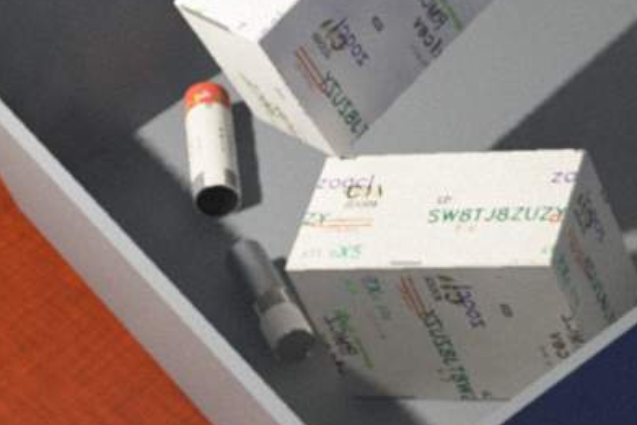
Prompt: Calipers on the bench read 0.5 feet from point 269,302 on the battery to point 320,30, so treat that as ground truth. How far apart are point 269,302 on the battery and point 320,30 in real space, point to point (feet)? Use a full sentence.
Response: The 3D distance between point 269,302 on the battery and point 320,30 comes to 0.5 feet.

